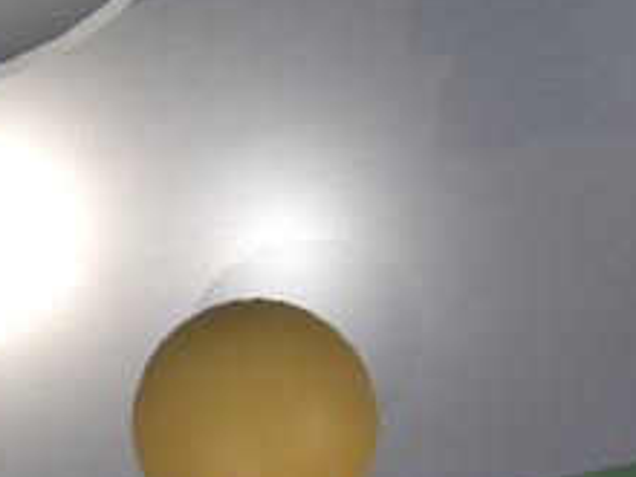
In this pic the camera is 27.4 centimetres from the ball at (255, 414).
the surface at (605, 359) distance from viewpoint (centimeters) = 36.6
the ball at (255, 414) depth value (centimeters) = 27.4
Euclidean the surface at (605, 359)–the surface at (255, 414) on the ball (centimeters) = 16.6
